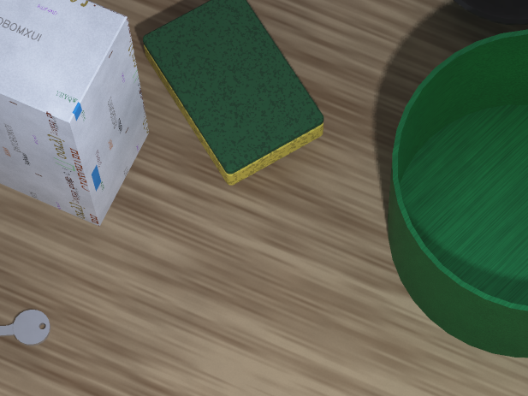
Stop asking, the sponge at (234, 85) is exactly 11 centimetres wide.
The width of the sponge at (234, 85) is 11 centimetres.
